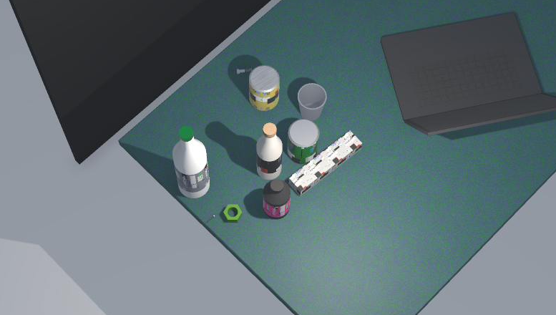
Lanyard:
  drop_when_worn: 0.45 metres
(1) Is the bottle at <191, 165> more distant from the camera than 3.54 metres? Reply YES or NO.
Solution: NO
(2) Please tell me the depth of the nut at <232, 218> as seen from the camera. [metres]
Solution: 2.5 metres.
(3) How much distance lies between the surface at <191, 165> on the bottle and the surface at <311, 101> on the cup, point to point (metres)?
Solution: It comes to 0.42 metres.
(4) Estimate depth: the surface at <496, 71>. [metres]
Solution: Its depth is about 2.68 metres.
